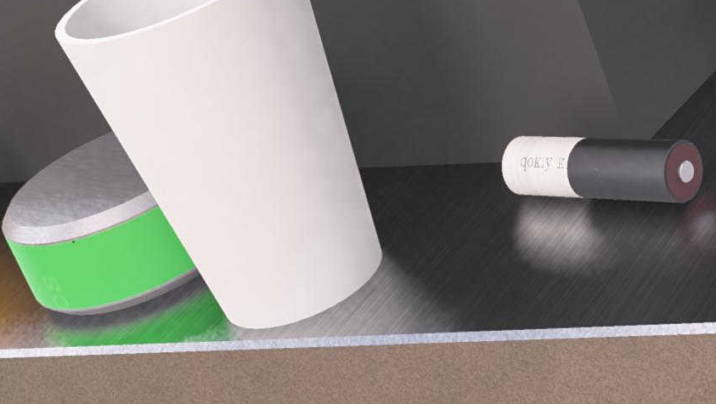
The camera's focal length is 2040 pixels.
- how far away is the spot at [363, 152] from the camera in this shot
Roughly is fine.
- Maybe 0.71 m.
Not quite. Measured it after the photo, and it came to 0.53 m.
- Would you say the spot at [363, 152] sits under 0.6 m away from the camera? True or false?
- true
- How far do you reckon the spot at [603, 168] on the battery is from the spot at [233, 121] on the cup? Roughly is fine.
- I get 0.08 m.
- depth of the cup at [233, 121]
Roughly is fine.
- Depth: 0.44 m.
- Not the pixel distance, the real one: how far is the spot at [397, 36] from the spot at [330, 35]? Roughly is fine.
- I get 0.02 m.
